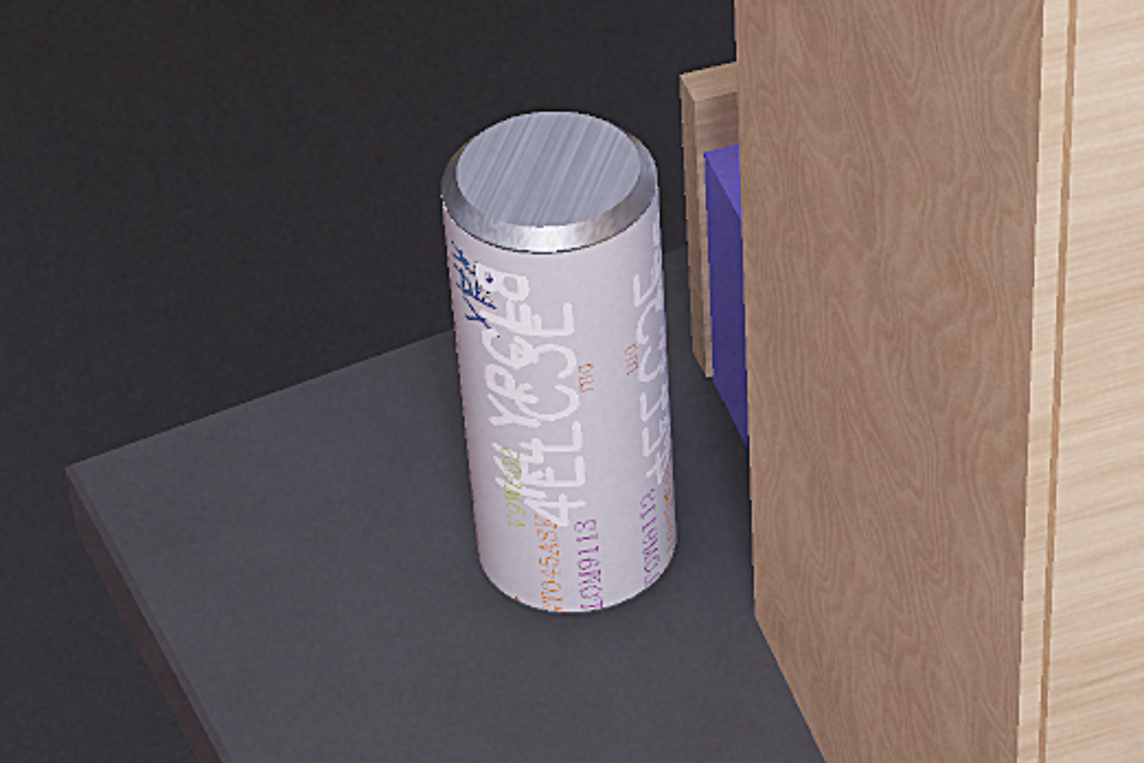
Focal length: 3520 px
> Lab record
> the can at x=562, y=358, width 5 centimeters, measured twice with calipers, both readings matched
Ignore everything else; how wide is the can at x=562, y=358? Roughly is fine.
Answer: 5 centimeters
